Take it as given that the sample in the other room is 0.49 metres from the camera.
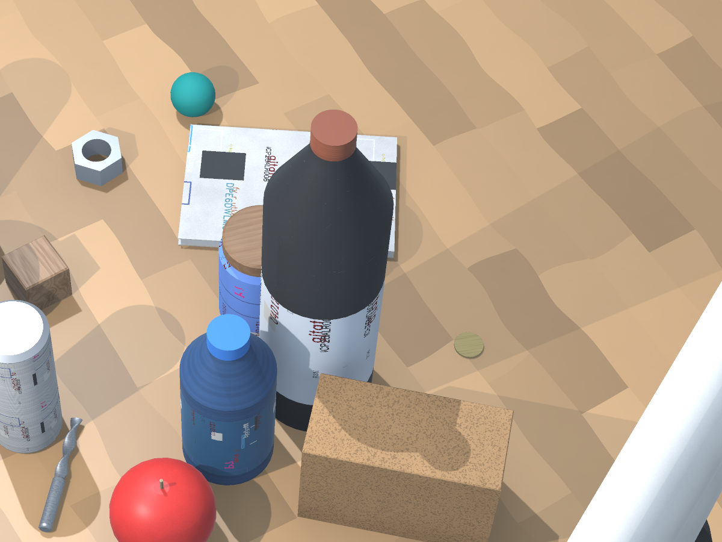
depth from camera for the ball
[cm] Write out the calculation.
True size ≈ 3.7 cm
Endpoints: (170, 94), (215, 94)
Apparent size = 215 - 170 = 45 px
Focal length ≈ 1830 px
Depth = focal length * true size / apparent size = 1830 * 3.7 / 45 = 150.5 cm
